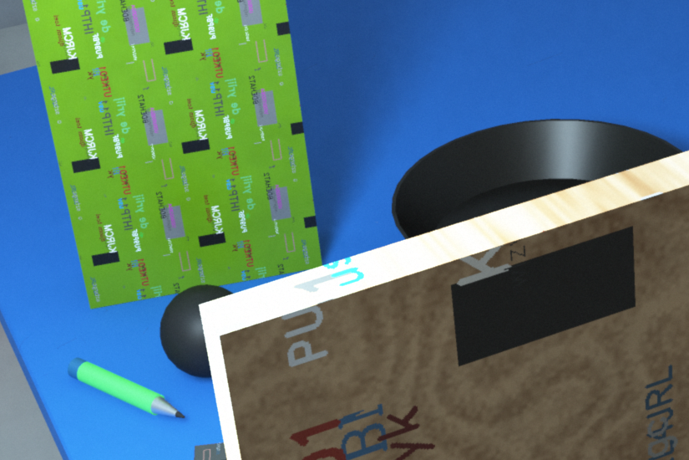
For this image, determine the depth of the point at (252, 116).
1.3 m
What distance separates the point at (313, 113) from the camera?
1.6 m
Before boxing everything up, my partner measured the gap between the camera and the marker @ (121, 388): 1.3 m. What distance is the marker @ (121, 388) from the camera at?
1.3 m
